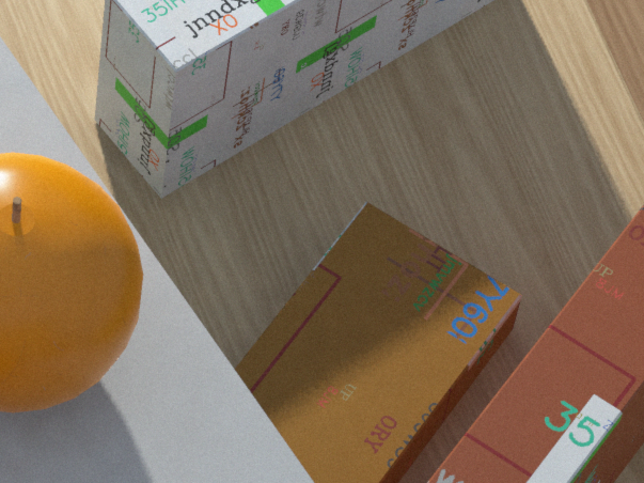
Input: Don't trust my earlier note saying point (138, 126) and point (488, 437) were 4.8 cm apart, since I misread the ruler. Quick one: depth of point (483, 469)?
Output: approximately 134.5 cm
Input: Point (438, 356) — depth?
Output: approximately 142.9 cm
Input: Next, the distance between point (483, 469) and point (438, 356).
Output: approximately 9.1 cm
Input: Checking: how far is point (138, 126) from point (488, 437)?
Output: approximately 20 cm
